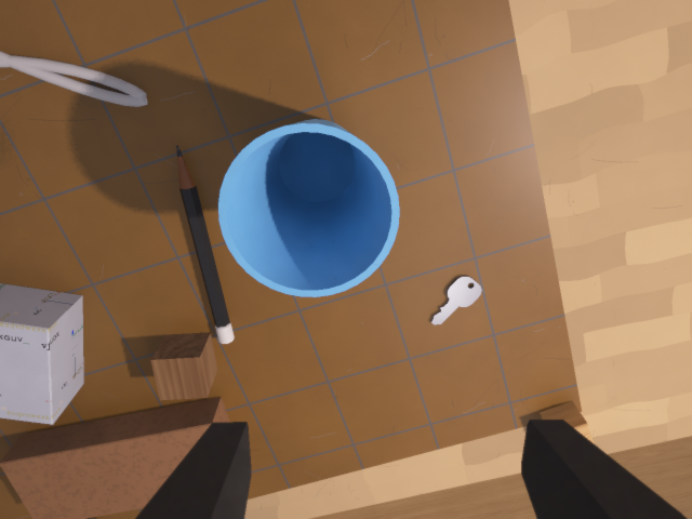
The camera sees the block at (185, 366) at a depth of 11.9 in.
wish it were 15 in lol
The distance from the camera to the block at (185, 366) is 11.9 in.
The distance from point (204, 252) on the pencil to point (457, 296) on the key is 6.1 in.
